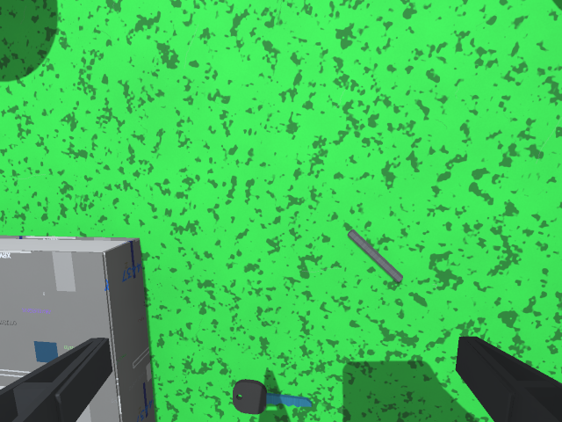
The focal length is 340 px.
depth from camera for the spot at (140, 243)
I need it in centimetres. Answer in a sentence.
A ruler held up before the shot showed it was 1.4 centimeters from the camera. I think there's been a mix-up: it looks like 21.1 centimeters, not 1.4 centimeters.
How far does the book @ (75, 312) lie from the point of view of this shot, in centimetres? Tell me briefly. Depth: 18.6 centimeters.
